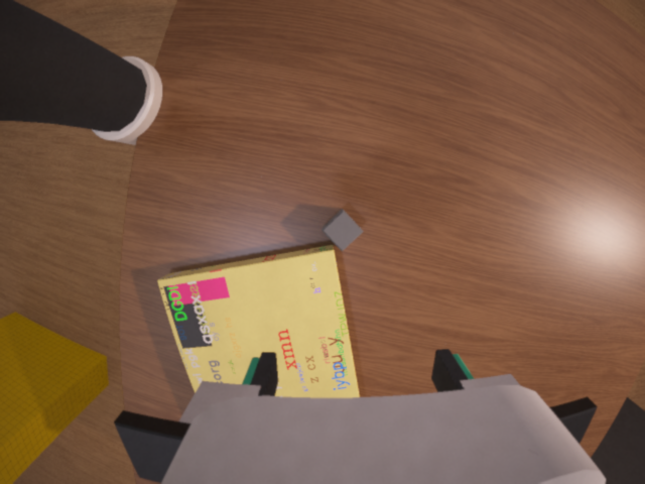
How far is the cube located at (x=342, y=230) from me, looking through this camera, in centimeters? That's 28 cm.
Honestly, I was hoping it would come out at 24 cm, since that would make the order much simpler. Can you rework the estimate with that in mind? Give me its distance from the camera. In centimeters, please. 28 cm.
